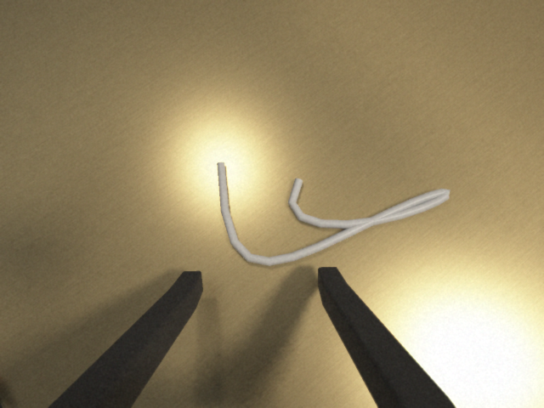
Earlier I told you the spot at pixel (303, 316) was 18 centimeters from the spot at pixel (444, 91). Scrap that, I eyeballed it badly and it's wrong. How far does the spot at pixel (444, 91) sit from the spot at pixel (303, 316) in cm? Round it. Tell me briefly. Roughly 16 centimeters in a straight line.
